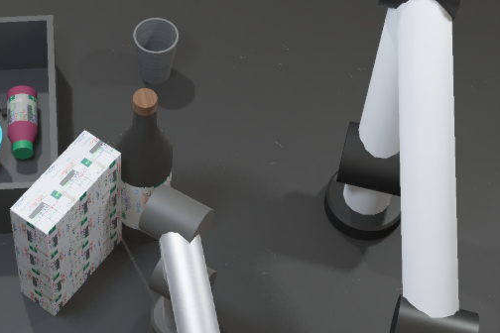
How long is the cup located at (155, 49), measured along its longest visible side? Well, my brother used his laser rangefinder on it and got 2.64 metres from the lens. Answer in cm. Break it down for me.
Distance = 264.0 cm (given)
Edges: (156, 18), (156, 83)
Apparent span = 83 - 18 = 65 px
Focal length ~ 1310 px
Physical span = distance * apparent span / focal length = 264.0 * 65 / 1310 = 13.1 cm
